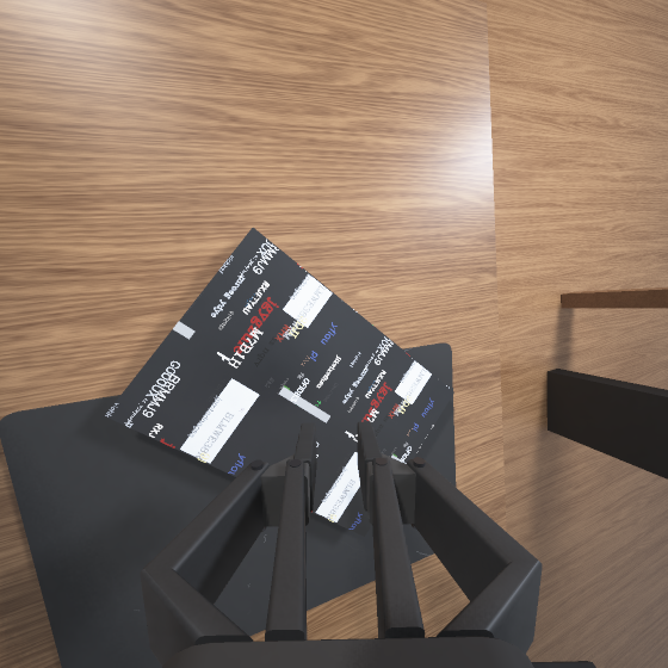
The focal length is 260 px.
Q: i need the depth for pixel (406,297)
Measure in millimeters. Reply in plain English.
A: Its depth is about 229mm.
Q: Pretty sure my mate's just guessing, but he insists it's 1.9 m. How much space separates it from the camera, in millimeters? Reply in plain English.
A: Approximately 229mm.
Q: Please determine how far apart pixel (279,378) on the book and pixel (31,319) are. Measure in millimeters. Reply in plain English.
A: It's about 147mm.
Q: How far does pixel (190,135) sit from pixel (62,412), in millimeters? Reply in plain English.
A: Looks like 189mm.
